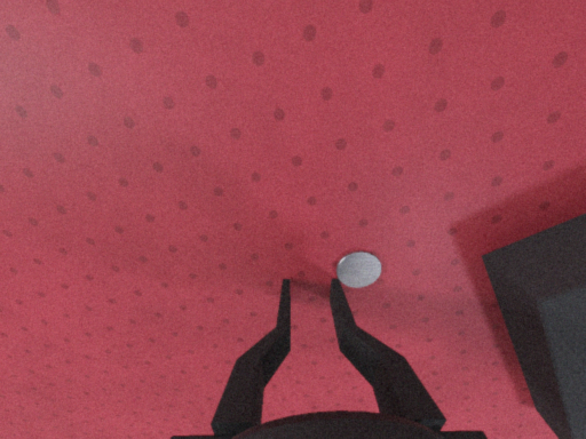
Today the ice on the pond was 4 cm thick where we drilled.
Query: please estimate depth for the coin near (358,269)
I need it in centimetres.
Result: The depth is 11.4 cm.
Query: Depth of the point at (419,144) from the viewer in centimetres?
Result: Maybe 8.8 cm.
